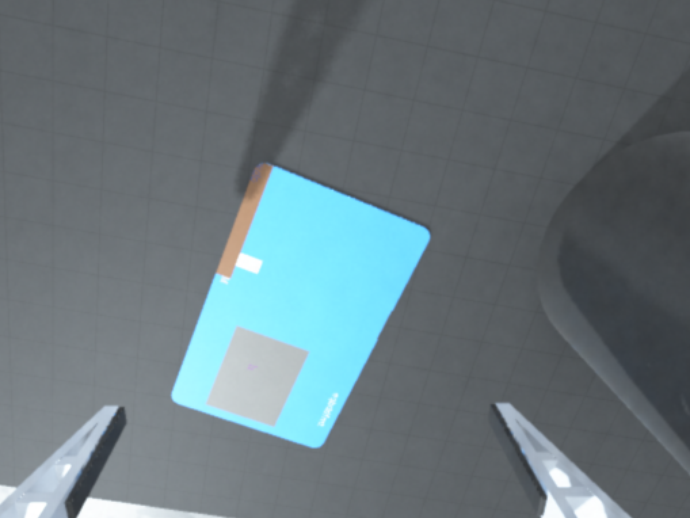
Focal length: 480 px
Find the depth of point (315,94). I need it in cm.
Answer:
12.7 cm
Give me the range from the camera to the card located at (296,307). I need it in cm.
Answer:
14.8 cm
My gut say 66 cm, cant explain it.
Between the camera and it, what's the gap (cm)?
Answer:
14.8 cm
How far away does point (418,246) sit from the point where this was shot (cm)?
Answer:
14.3 cm
